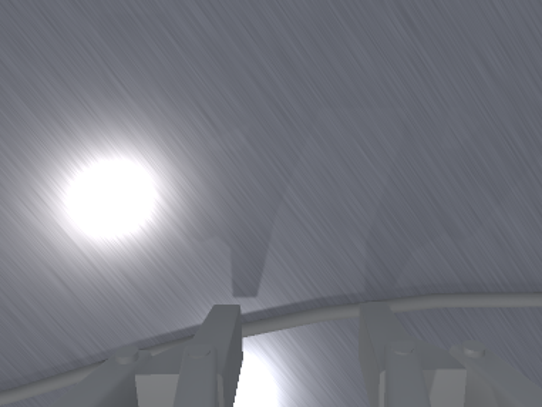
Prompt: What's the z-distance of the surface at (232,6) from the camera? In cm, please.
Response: about 12.1cm

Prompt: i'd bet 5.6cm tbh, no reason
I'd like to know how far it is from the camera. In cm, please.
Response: about 12.1cm

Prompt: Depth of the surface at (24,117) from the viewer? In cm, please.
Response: about 13.2cm

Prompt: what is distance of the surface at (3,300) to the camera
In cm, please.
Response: about 14.5cm

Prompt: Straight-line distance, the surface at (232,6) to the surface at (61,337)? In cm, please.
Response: about 11.2cm

